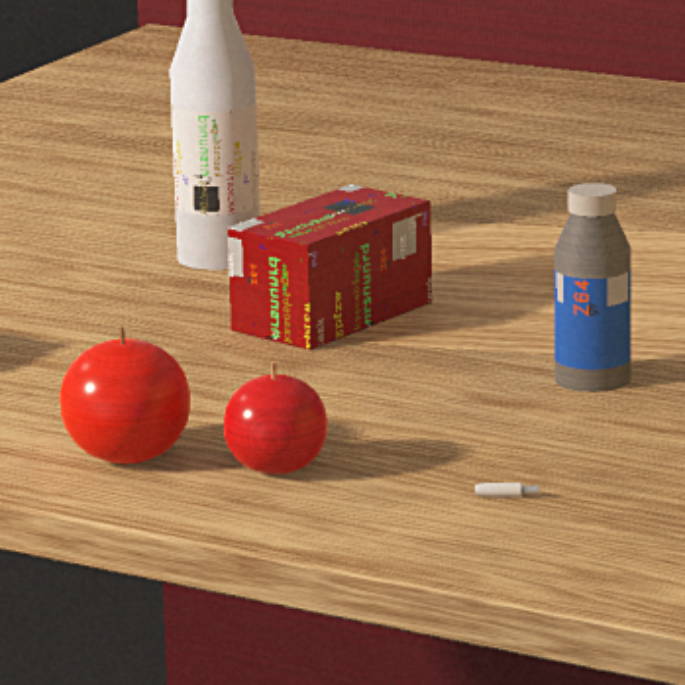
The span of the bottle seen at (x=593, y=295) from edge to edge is 0.05 m.
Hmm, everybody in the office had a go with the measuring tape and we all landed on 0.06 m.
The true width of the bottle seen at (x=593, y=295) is 0.06 m.
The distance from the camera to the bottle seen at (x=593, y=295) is 2.93 m.
